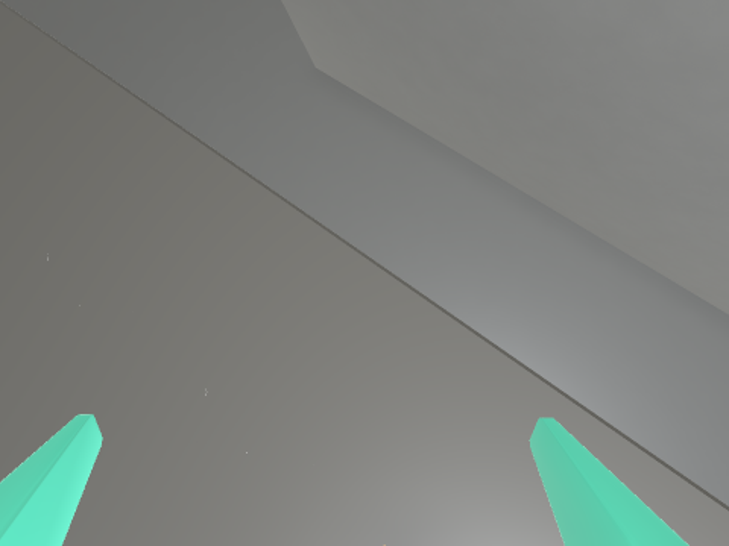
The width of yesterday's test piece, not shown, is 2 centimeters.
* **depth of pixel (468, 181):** 117.2 centimeters
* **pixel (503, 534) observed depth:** 26.7 centimeters
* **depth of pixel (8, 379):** 32.6 centimeters
